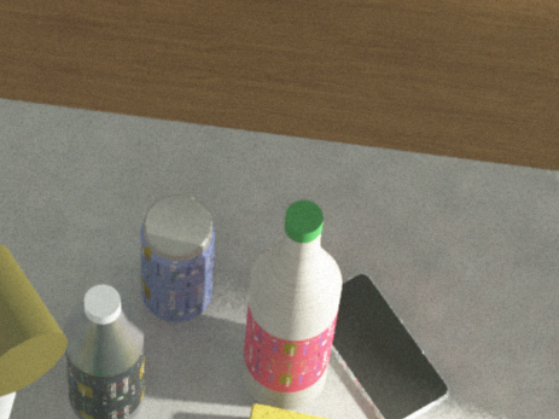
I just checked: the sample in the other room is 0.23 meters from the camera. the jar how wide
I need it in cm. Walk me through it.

Distance ≈ 198.0 cm
Edge pixels: (140, 258), (213, 258)
Size in pixels = 213 - 140 = 73 px
Focal length ≈ 2260 px
Actual size = distance × size in pixels / focal length = 198.0 × 73 / 2260 = 6.4 cm
